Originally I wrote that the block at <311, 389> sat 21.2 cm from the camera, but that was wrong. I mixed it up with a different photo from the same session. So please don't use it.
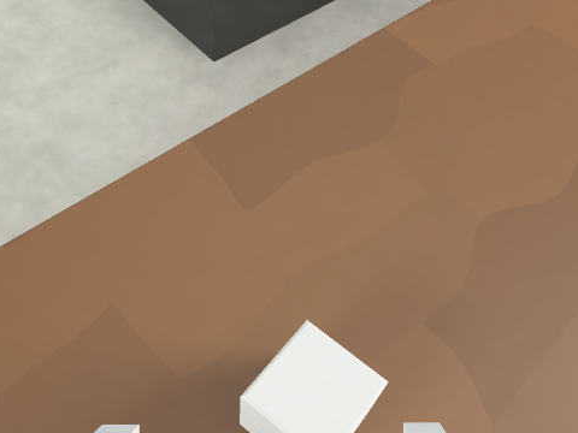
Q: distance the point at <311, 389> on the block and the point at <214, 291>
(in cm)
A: Just about 9 cm.
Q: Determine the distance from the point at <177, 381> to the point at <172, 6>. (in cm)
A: 129.4 cm or so.
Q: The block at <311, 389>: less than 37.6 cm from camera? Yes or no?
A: Yes.
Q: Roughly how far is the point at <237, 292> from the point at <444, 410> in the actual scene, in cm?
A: Roughly 12 cm in a straight line.
